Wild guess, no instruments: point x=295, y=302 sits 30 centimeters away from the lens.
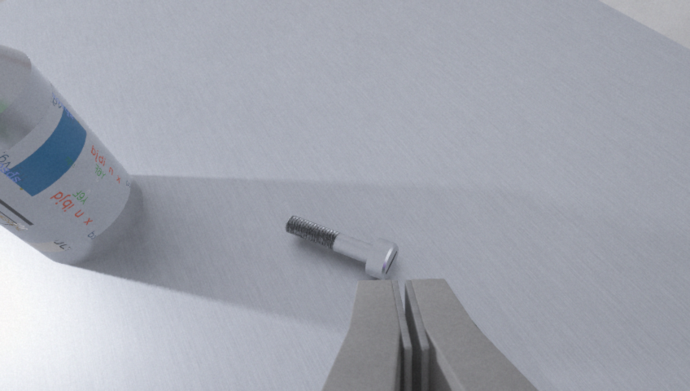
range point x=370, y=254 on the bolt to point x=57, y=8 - 42 centimeters
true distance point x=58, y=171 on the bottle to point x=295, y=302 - 13 centimeters
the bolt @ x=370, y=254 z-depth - 22 centimeters
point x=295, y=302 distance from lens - 23 centimeters
